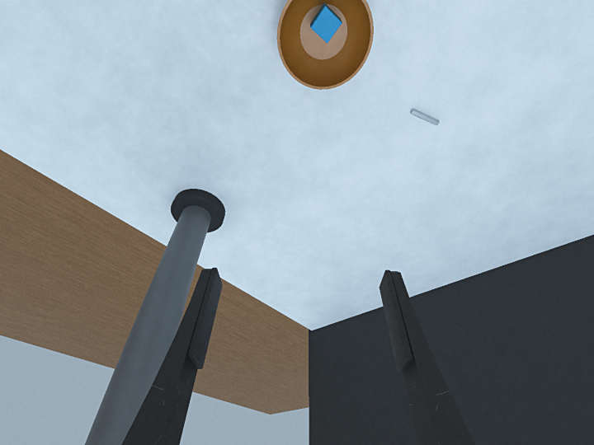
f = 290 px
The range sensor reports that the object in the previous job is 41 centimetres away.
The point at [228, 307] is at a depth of 261.2 centimetres.
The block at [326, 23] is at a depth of 29 centimetres.
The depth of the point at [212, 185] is 47.3 centimetres.
